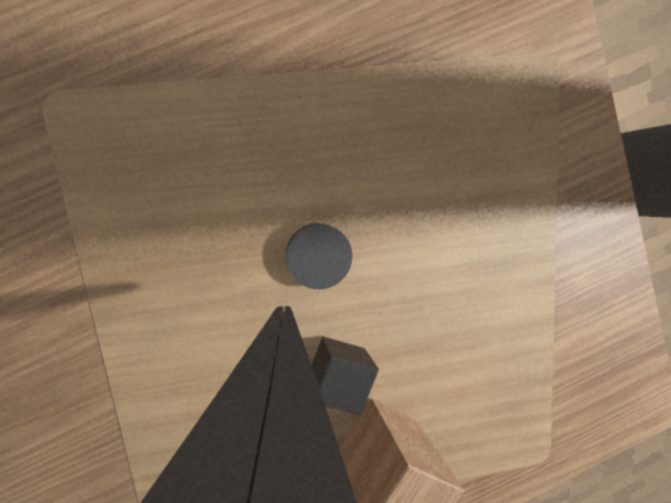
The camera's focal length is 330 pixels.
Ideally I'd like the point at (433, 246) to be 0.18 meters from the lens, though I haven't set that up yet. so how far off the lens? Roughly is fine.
0.22 meters

